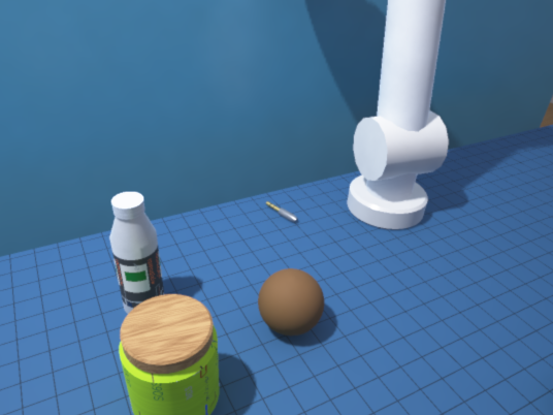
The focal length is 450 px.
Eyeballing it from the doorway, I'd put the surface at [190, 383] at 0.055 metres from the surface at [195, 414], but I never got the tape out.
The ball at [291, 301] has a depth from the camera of 0.444 metres.
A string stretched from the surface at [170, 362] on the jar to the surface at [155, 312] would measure 0.053 metres.
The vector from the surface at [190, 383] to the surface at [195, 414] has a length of 0.045 metres.
